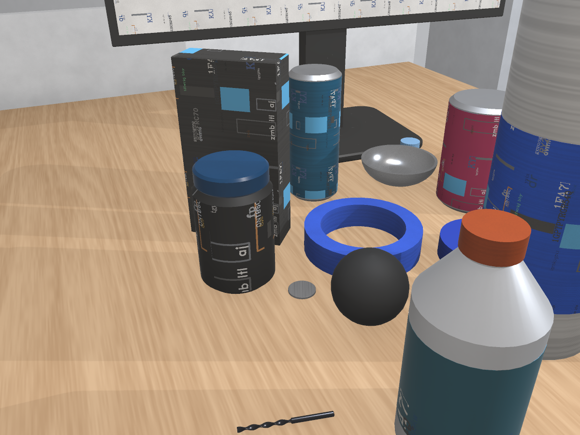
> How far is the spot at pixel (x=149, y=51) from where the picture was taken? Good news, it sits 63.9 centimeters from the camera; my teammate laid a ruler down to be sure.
63.9 centimeters
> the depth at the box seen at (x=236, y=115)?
Around 31.5 centimeters
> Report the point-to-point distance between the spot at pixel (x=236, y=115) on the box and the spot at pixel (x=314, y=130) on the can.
Around 7.7 centimeters
